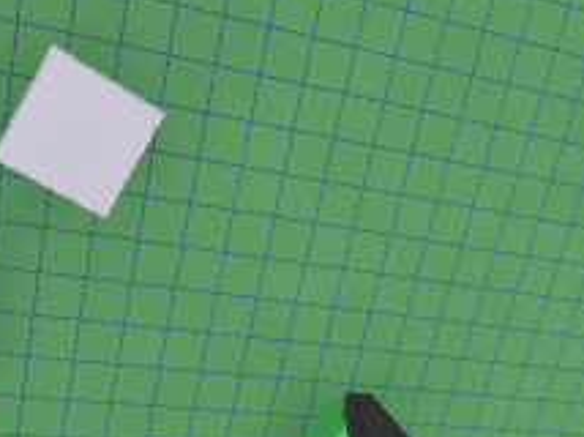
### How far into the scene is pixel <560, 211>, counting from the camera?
Maybe 27.8 centimeters.

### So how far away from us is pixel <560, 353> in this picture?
Estimated at 29.6 centimeters.

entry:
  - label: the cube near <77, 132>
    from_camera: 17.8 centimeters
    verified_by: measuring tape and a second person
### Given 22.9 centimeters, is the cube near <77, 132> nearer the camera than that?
Yep

